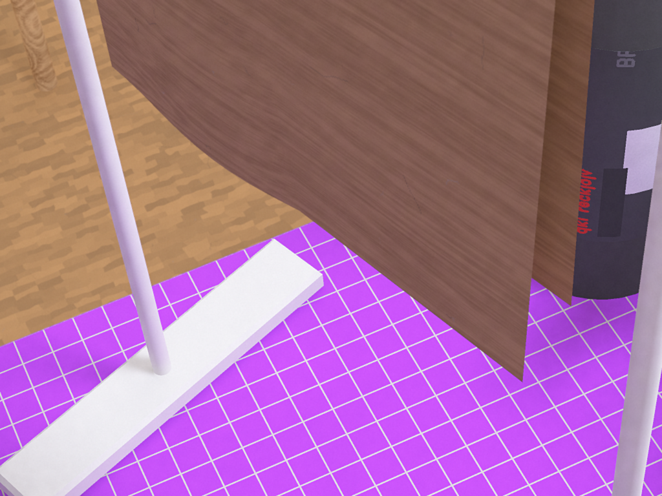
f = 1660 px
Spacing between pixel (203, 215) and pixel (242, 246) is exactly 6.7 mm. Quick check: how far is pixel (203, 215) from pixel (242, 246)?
It looks closer to 6.7 centimeters, so I'd double-check that 6.7 mm.
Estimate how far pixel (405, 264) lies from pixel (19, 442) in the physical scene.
29.4 centimeters
